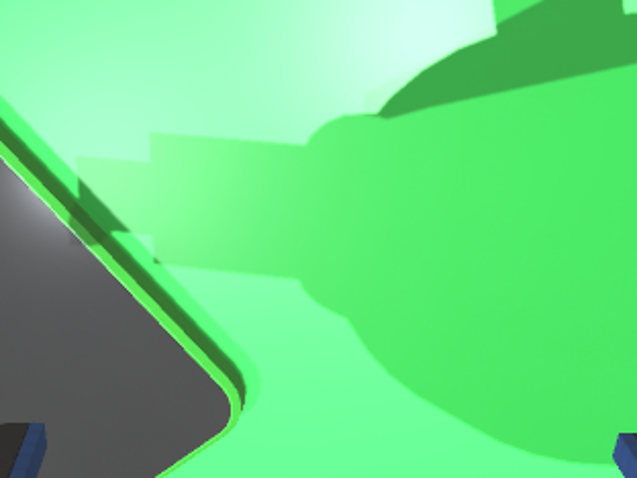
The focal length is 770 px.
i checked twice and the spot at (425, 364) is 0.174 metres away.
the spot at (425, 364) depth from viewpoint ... 0.174 metres
